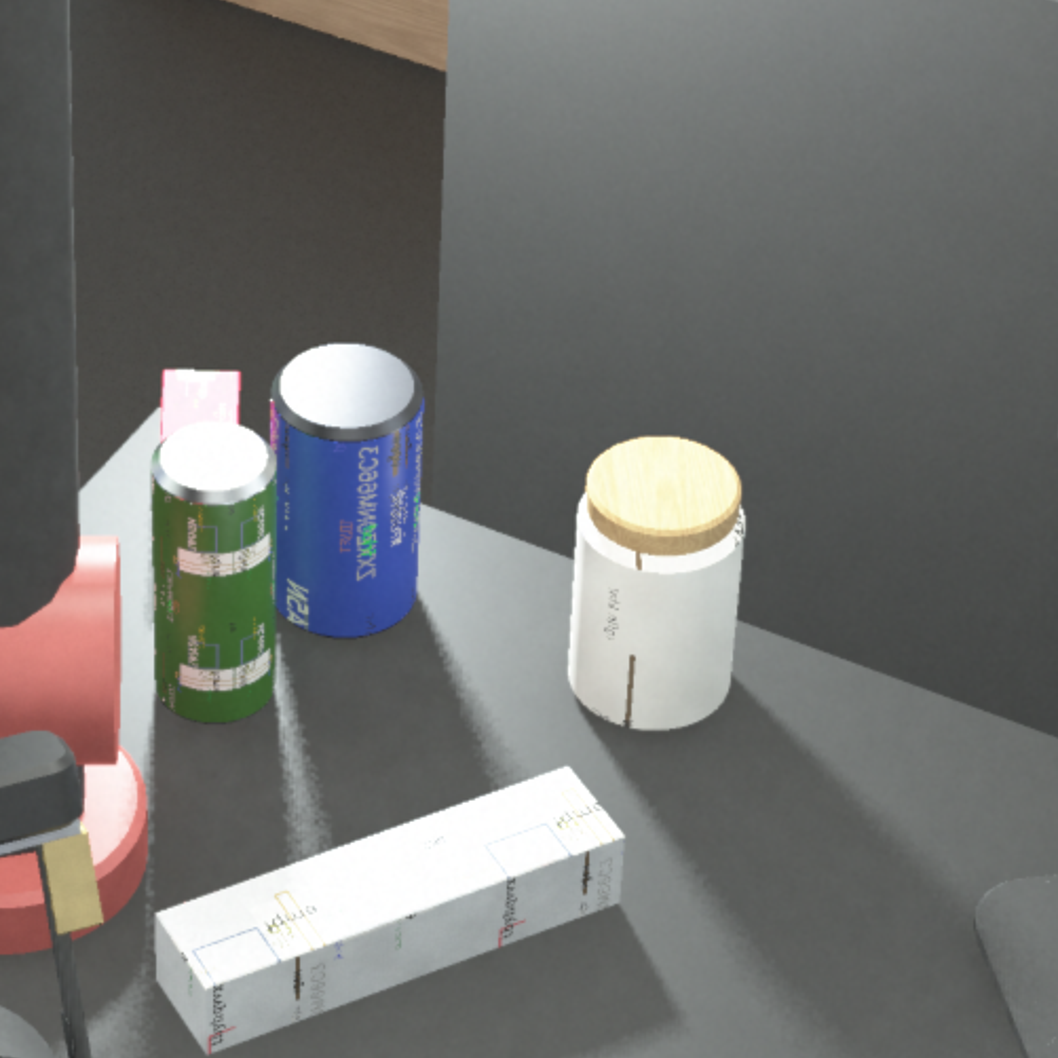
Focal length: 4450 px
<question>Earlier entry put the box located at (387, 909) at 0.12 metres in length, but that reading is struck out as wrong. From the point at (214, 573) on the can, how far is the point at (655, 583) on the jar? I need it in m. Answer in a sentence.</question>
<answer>Going straight from the point at (214, 573) on the can to the point at (655, 583) on the jar covers 0.19 metres.</answer>
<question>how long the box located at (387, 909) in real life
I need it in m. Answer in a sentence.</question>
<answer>The longest visible dimension of the box located at (387, 909) is 0.2 metres.</answer>
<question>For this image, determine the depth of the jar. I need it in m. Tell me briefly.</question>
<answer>Measured from the camera, the jar is 1.88 metres away.</answer>
